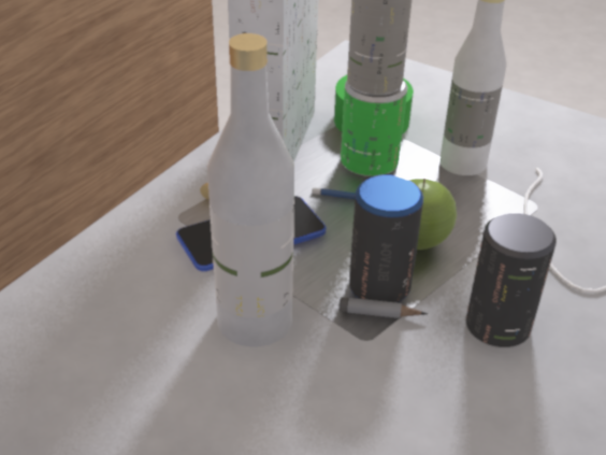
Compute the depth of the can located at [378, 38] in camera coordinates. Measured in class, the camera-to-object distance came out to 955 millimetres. 955 millimetres, as you mentioned.
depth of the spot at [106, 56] Depth: 1312 millimetres.
